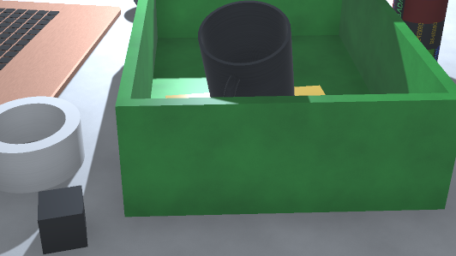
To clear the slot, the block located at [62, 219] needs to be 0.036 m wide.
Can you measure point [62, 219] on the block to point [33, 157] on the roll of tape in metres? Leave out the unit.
0.091
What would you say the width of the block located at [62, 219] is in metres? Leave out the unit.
0.039
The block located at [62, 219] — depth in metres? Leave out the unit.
0.498
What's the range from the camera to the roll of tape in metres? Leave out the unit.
0.566
